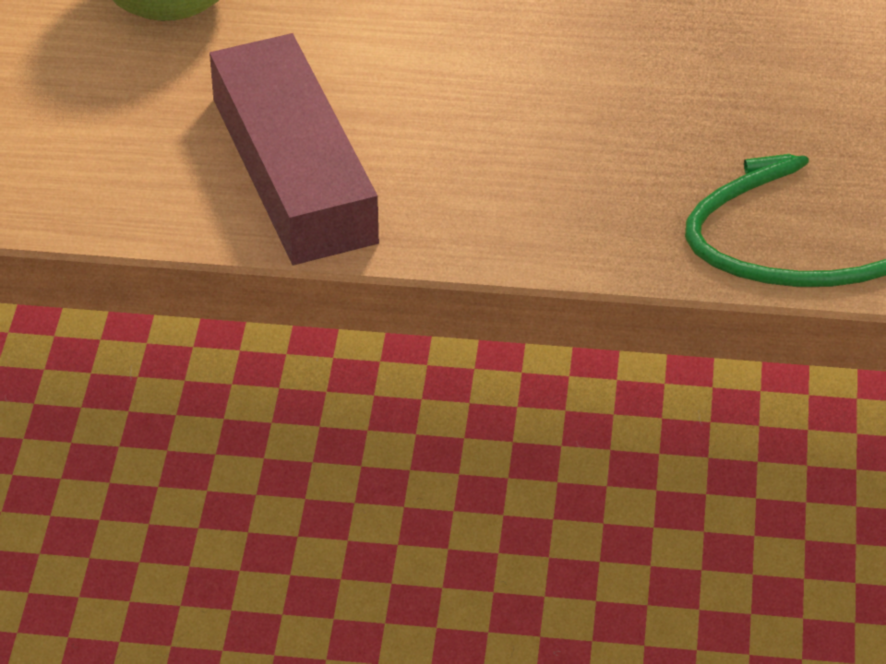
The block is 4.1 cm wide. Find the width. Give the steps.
Real span = 4.1 cm (from the question)
Answer: 4.1 cm
